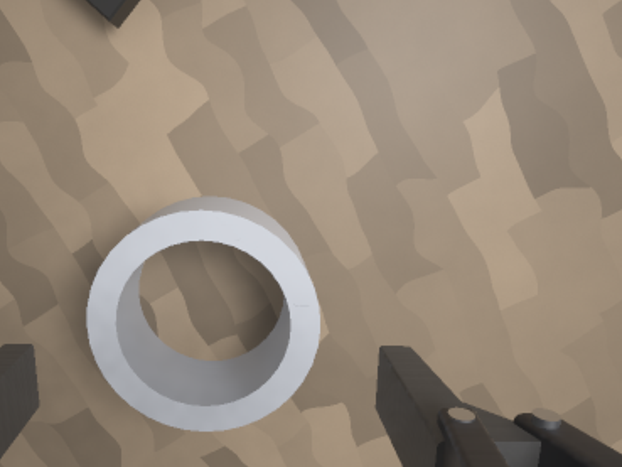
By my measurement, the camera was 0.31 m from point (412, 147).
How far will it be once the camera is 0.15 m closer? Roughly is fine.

0.16 m

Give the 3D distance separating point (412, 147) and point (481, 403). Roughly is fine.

approximately 0.17 m

